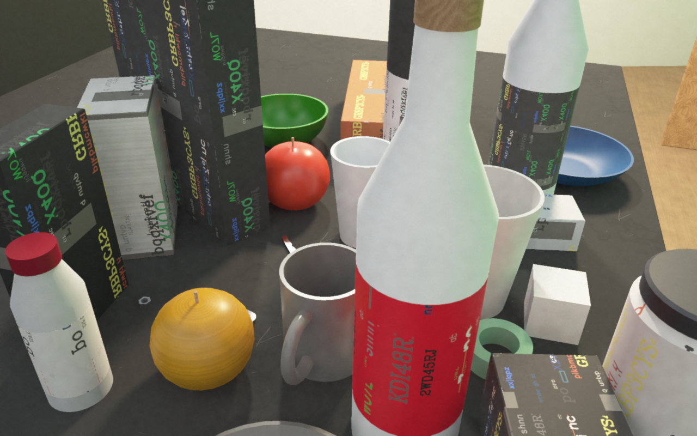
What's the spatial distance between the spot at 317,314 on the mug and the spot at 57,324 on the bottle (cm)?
Approx. 17.2 cm.
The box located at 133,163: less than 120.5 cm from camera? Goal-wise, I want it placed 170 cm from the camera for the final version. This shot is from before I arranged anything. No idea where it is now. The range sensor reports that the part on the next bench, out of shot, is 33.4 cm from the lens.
Yes.
